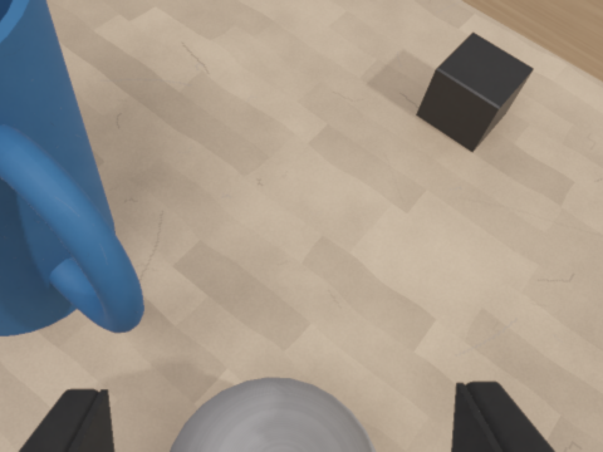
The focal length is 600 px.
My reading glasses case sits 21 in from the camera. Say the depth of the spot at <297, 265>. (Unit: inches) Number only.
9
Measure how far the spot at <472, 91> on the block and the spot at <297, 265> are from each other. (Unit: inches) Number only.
4
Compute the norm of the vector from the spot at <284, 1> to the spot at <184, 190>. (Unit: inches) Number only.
5
